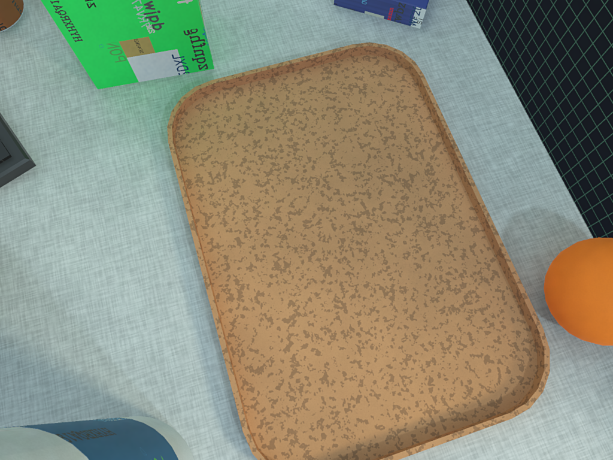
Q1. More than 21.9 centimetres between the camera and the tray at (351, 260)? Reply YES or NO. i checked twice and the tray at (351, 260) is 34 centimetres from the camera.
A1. YES

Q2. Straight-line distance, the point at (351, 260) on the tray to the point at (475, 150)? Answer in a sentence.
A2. Measured in 3D, the distance from the point at (351, 260) on the tray to the point at (475, 150) is 13 centimetres.

